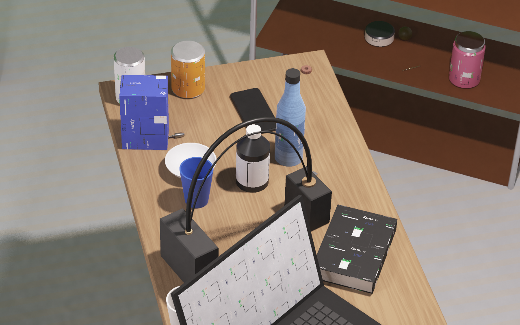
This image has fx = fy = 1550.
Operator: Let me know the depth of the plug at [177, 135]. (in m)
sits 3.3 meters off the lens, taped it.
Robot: 3.3
